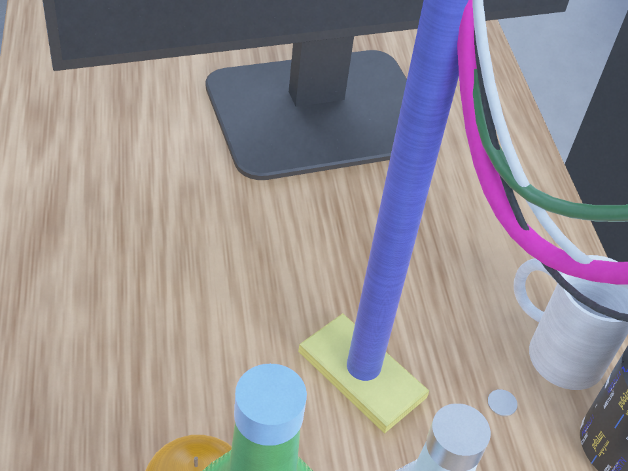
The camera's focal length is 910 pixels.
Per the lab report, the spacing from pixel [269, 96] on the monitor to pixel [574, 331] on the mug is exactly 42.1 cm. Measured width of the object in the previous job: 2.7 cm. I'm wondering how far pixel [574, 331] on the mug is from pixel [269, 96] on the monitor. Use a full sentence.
Taking depth into account, pixel [269, 96] on the monitor and pixel [574, 331] on the mug are 42.1 cm apart.
